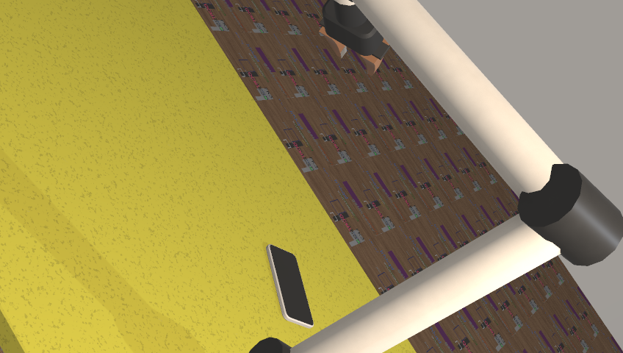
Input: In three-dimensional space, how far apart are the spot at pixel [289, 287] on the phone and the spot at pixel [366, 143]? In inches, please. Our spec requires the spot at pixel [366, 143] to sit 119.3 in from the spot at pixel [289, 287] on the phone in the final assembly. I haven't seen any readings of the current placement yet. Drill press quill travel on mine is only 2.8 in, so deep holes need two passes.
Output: 115.6
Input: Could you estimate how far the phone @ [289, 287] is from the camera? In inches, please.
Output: 59.8
